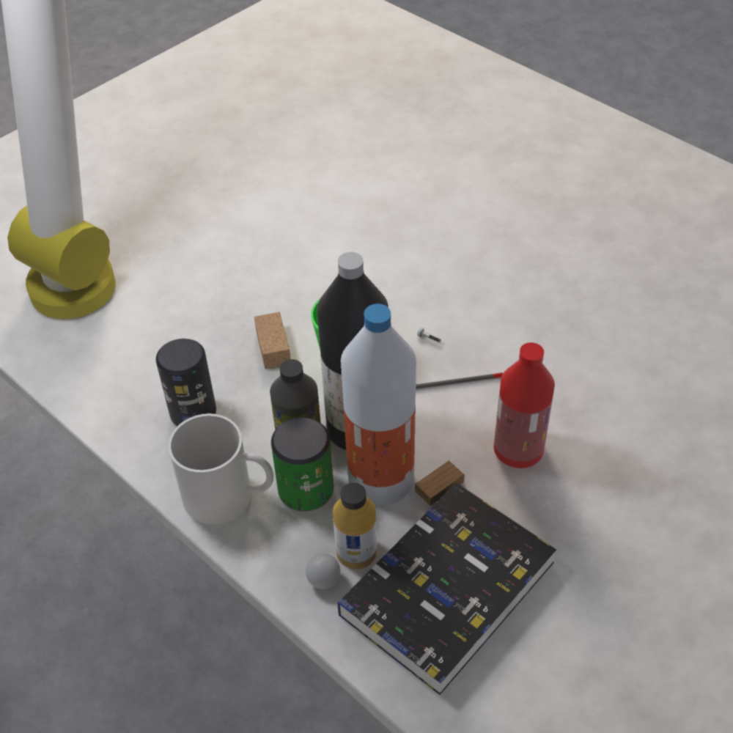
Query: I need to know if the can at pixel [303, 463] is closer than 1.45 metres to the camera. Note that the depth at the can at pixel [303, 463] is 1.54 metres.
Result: no
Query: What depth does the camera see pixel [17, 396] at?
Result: 3.25 metres
